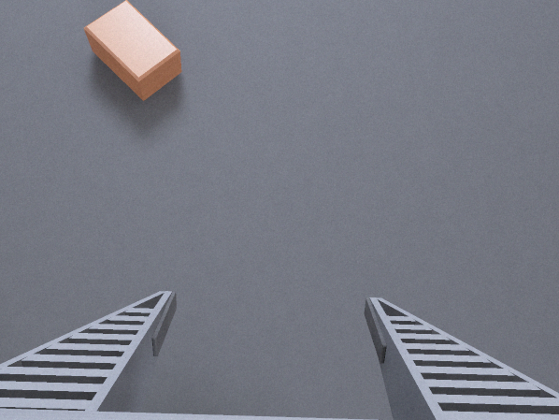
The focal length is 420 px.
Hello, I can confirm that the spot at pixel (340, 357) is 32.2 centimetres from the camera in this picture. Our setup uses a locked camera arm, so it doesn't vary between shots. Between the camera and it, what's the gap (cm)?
32.2 centimetres

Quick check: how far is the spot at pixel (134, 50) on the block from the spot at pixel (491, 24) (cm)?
35.7 centimetres

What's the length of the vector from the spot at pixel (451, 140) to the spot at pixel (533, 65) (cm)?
13.9 centimetres

